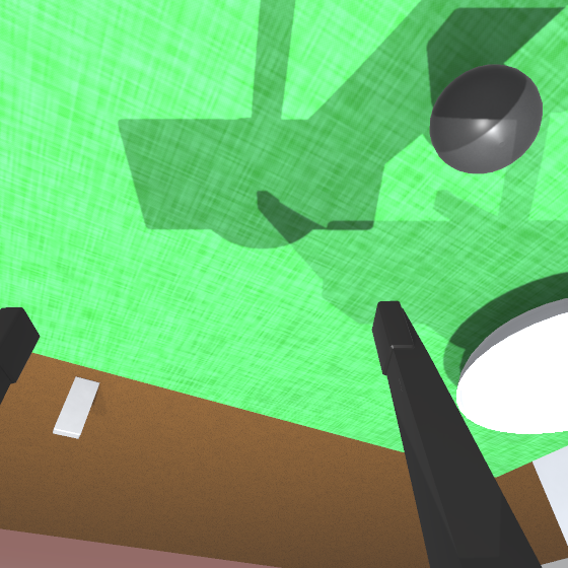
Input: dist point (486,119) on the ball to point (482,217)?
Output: 102 mm
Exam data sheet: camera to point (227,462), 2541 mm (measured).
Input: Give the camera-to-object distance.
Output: 2541 mm
